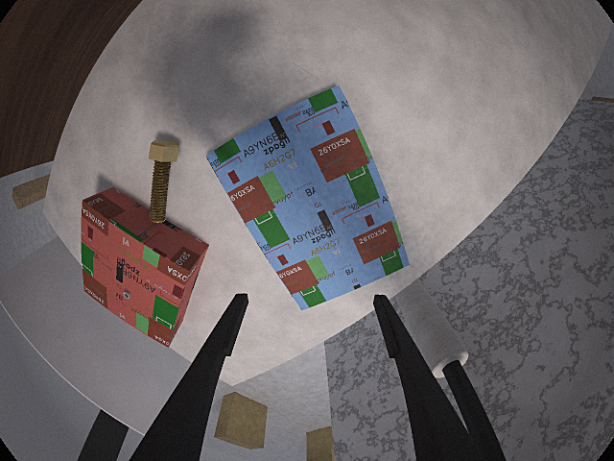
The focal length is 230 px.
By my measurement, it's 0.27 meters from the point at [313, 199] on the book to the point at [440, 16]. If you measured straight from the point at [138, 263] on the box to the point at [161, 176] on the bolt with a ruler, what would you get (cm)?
9.5 centimetres
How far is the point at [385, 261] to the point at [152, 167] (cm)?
29.1 centimetres
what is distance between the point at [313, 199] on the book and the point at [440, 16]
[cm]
27 centimetres
